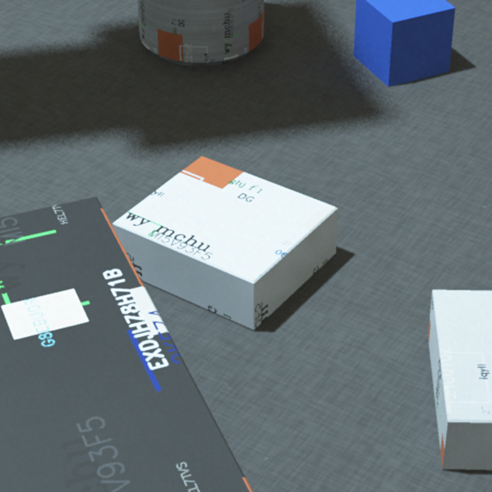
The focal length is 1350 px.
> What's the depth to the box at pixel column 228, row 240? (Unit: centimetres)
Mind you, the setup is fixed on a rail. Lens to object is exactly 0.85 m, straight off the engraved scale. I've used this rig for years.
It's 85 centimetres away.
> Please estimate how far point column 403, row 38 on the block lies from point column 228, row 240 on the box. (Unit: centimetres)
Straight line: 29.6 centimetres.
